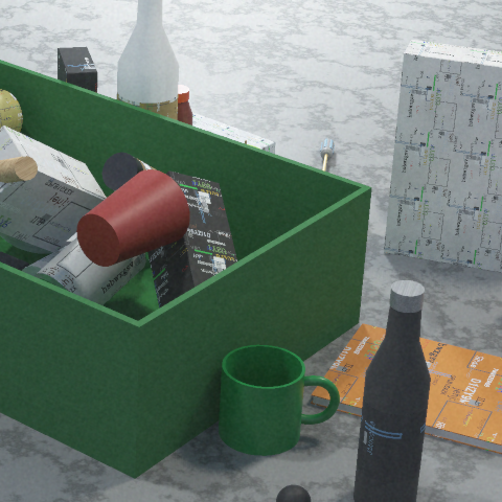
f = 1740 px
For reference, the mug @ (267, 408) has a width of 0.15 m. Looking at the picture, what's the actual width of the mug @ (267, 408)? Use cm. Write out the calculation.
True size = 15.0 cm, as given
There's nothing to calculate: the width is 15.0 cm.
